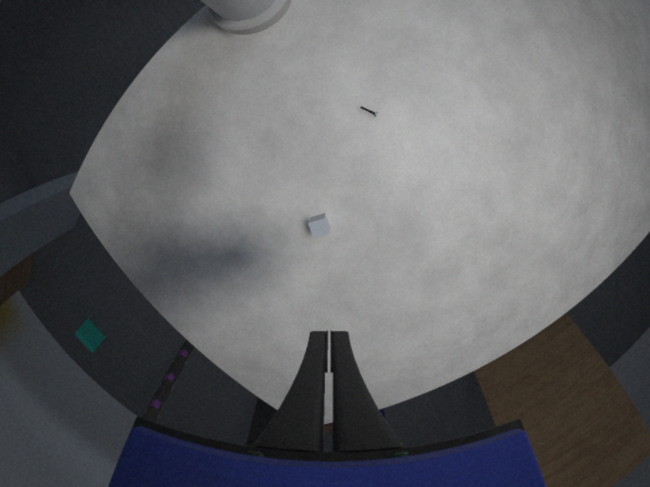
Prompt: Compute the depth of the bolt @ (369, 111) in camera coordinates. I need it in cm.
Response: Around 23.5 cm

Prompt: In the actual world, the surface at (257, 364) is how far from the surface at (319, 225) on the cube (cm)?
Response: Around 29.3 cm

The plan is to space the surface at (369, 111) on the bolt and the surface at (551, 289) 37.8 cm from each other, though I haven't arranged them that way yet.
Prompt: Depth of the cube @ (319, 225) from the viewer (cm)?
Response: Around 27.6 cm

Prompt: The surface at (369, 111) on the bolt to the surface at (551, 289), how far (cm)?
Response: Around 41.3 cm

